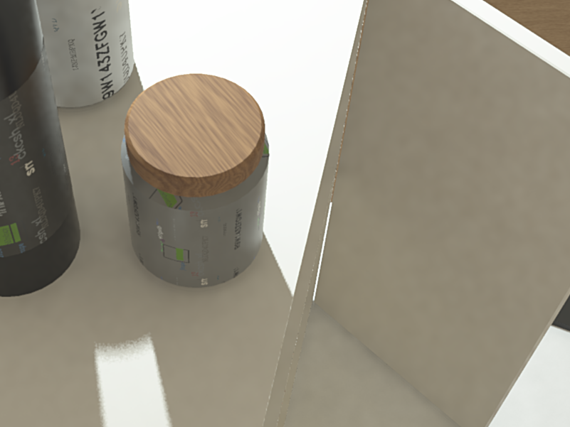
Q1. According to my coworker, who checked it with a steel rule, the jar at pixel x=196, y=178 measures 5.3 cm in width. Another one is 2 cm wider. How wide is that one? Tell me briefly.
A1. It works out to 7.3 cm.

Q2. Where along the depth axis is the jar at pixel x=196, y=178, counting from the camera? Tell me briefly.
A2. The camera is 35.7 cm from the jar at pixel x=196, y=178.

